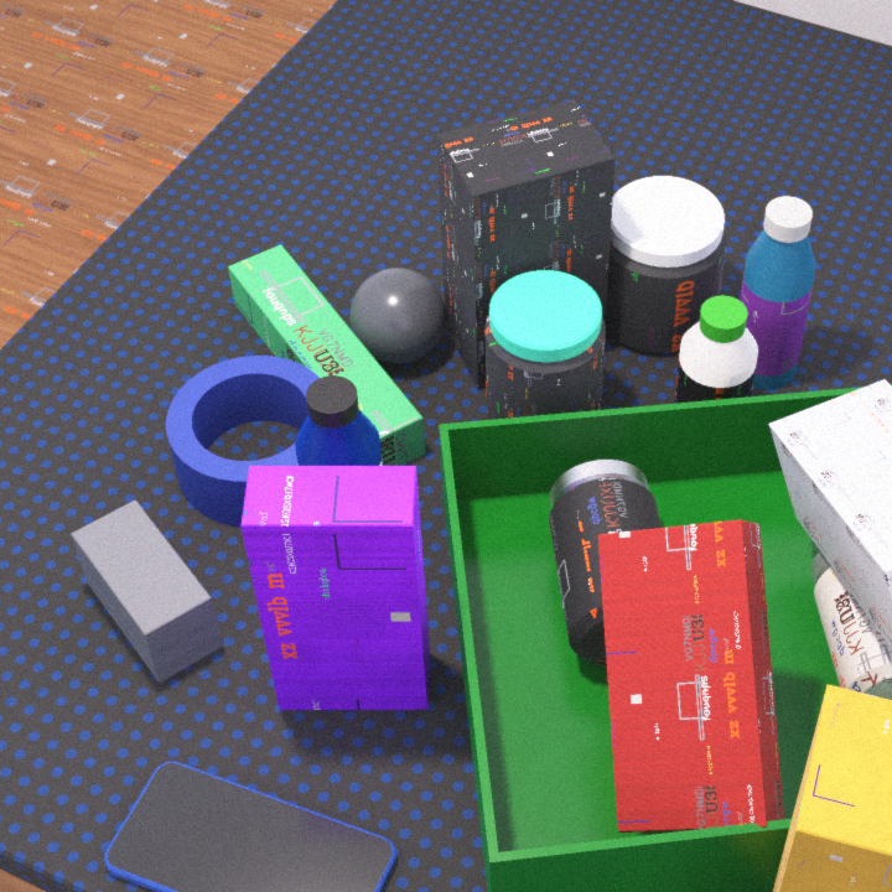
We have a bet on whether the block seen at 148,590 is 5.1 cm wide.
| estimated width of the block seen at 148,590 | 5.3 cm |
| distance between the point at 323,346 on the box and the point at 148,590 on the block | 23.1 cm |
